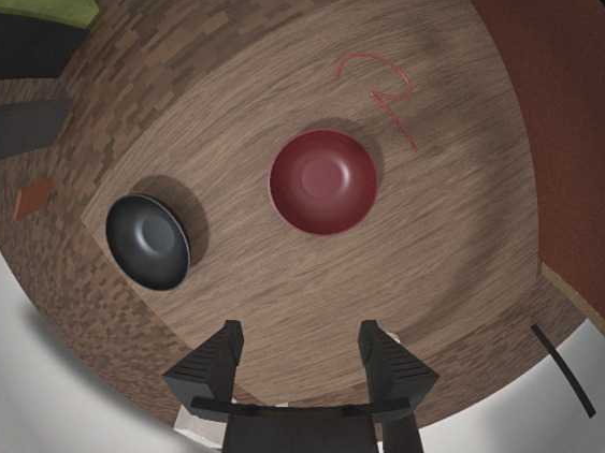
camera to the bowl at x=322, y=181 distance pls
The bowl at x=322, y=181 sits 0.345 meters from the camera.
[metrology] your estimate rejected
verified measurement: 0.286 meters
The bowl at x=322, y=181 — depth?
The bowl at x=322, y=181 sits 0.286 meters from the camera.
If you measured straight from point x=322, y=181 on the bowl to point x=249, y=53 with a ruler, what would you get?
Point x=322, y=181 on the bowl and point x=249, y=53 are 0.184 meters apart.
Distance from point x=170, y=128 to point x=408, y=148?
The 3D distance between point x=408, y=148 and point x=170, y=128 comes to 0.305 meters.
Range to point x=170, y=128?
The depth of point x=170, y=128 is 0.262 meters.
